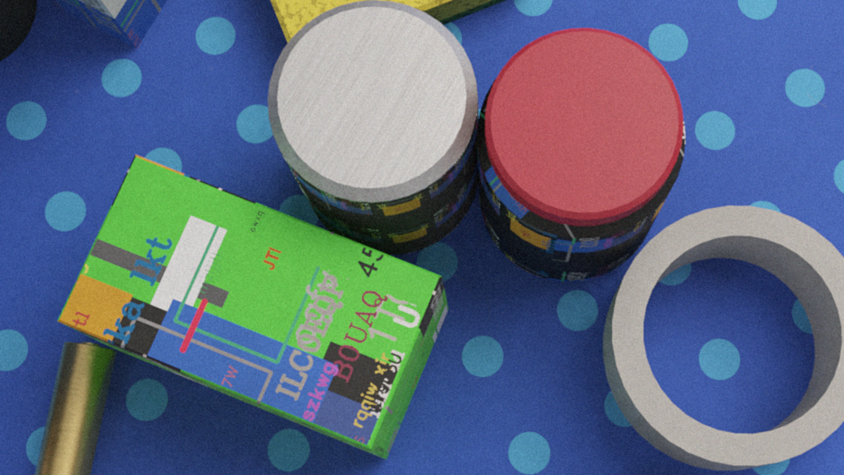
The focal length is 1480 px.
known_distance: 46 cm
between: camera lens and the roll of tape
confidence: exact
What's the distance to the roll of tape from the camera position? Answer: 46 cm
